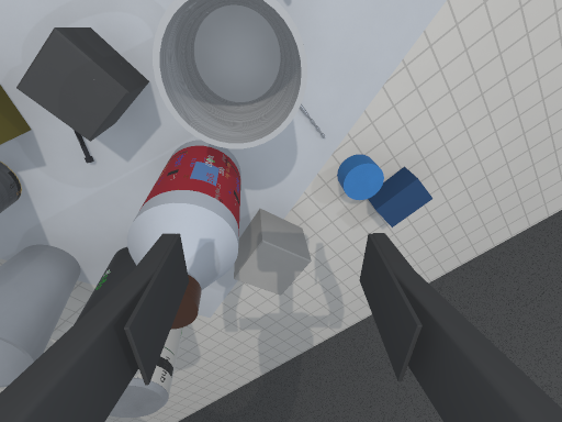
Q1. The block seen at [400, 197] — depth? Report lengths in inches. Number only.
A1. 10.8

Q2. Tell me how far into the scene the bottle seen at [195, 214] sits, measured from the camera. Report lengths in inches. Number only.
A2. 6.3

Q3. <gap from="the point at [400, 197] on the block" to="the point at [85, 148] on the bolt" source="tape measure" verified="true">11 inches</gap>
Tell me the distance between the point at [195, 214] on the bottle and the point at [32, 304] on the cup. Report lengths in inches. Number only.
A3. 7.6

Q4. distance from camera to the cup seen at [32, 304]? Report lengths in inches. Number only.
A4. 9.2

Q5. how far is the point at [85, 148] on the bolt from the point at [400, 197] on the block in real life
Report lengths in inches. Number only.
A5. 11

